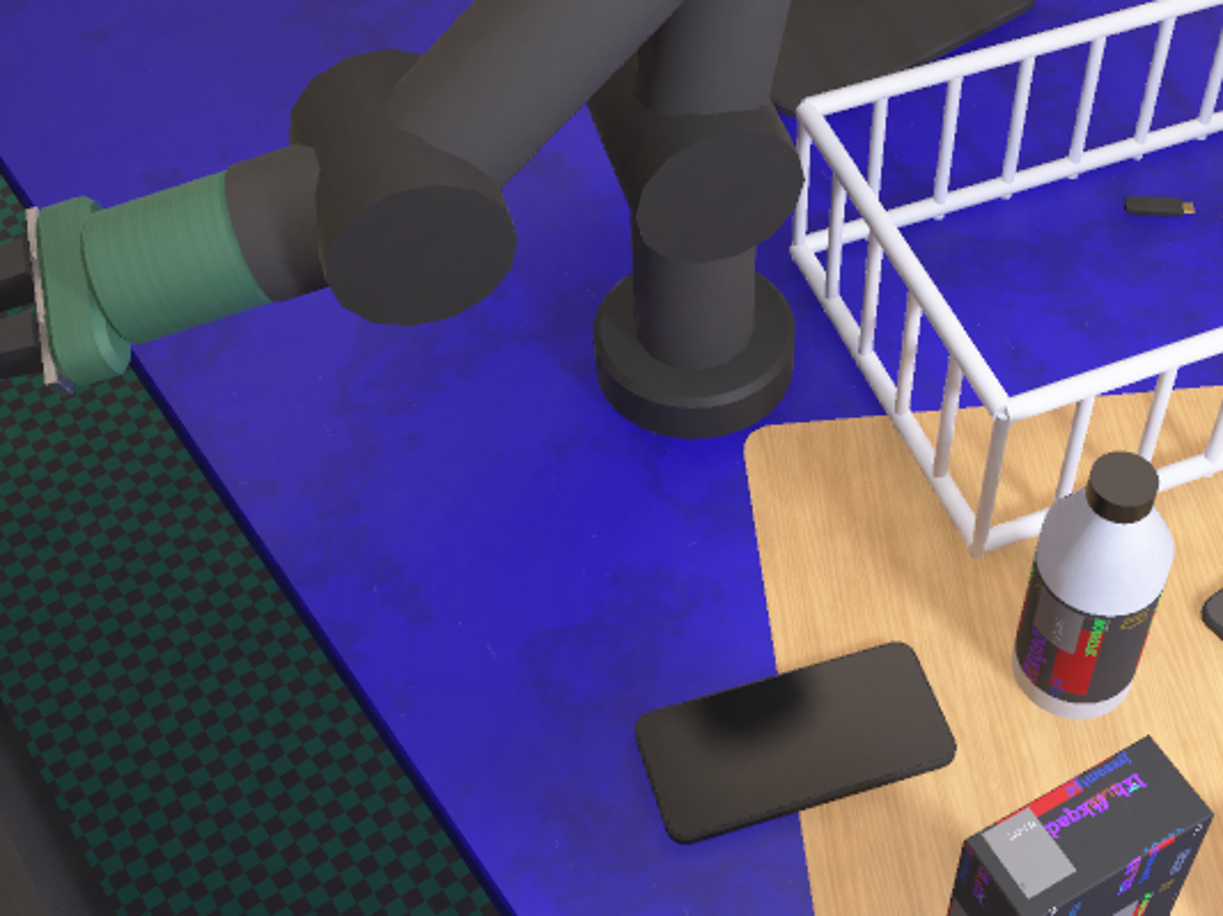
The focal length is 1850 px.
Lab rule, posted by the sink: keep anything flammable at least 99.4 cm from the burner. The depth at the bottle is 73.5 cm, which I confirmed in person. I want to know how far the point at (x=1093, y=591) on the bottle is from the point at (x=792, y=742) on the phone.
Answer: 14.9 cm
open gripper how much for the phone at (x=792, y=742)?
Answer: 6.1 cm
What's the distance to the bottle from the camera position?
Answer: 73.5 cm
